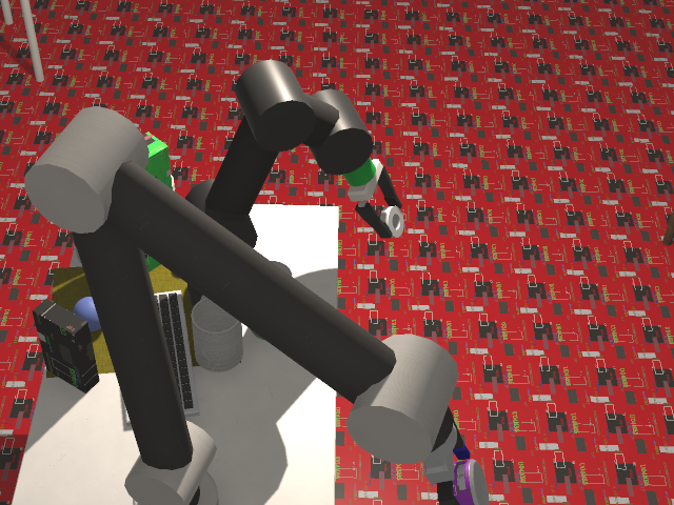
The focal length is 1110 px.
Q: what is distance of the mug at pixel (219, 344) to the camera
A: About 2.02 meters
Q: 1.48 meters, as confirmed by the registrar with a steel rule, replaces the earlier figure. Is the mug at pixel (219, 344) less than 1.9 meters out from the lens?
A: Yes
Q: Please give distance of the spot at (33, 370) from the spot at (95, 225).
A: About 1.28 meters
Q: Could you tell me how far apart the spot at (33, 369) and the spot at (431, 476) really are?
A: About 1.32 meters
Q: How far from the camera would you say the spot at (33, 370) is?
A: About 2.17 meters
